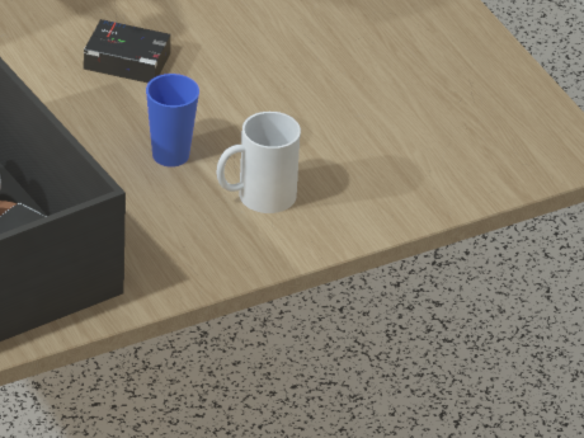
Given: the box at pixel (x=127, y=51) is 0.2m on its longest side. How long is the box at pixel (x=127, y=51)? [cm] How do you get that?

True size = 20.0 cm (as stated)
There's nothing to calculate: the length is 20.0 cm.
